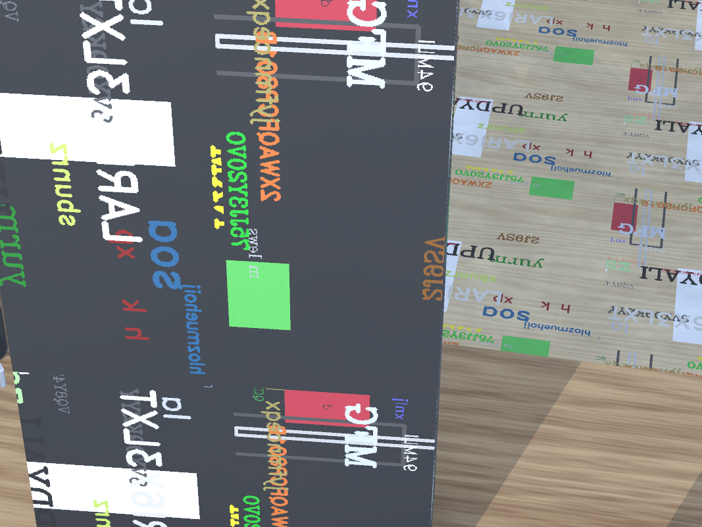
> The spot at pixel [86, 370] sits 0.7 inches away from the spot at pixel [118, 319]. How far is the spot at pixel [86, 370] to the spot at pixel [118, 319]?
According to the information above, 0.7 inches.
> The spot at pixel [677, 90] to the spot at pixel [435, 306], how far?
67 inches
